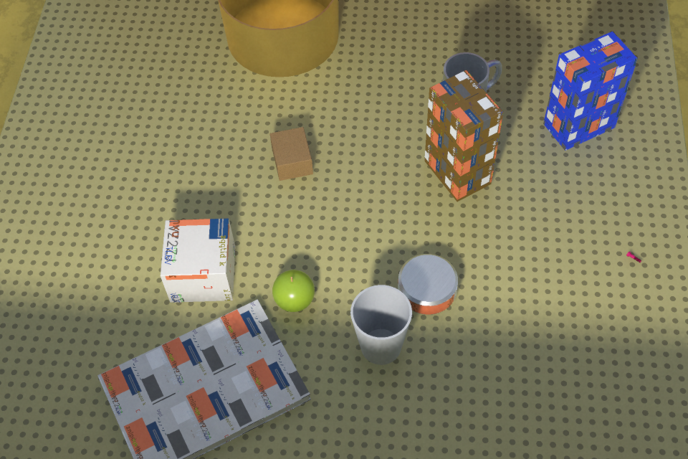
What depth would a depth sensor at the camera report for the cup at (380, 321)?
1.38m.
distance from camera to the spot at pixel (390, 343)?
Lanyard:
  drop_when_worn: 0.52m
1.29m.
